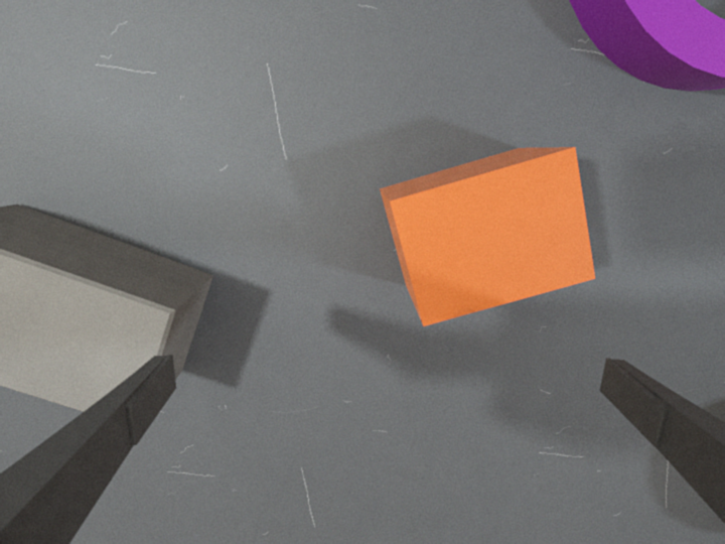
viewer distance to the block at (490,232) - 12 cm
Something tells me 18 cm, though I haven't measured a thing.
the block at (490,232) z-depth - 12 cm
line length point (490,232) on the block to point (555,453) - 11.7 cm
